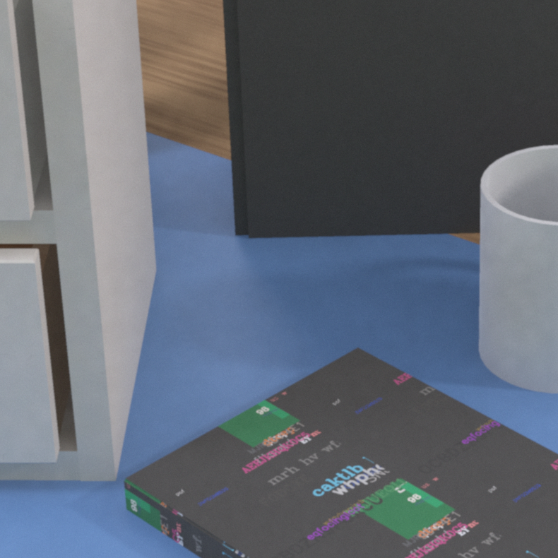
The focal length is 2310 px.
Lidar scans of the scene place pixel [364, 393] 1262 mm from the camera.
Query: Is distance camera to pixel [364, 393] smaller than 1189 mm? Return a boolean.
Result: False
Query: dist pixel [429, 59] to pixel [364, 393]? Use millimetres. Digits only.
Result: 231
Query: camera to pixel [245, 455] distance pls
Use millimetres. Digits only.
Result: 1216
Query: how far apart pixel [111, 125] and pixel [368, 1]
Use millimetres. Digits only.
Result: 217
